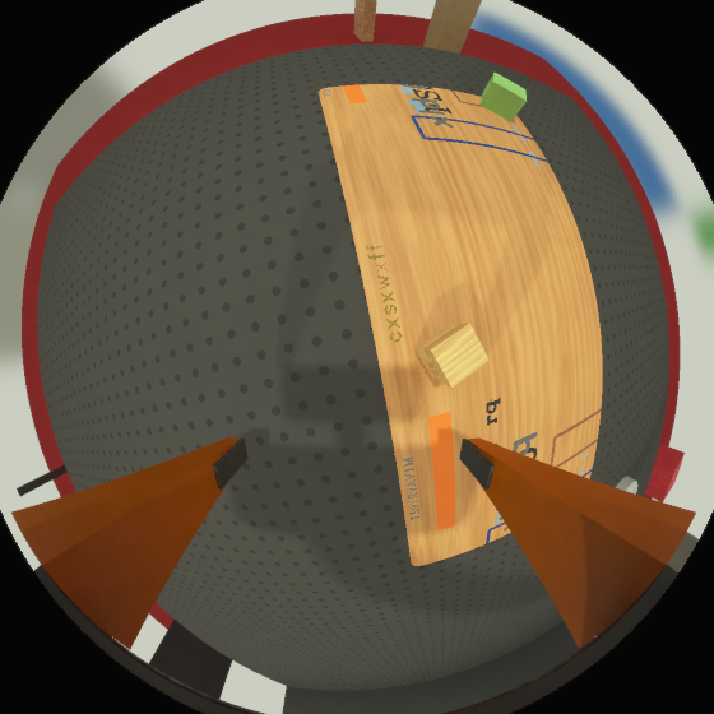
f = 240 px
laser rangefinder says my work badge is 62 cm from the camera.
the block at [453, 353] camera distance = 10 cm
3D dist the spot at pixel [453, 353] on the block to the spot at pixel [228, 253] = 14 cm
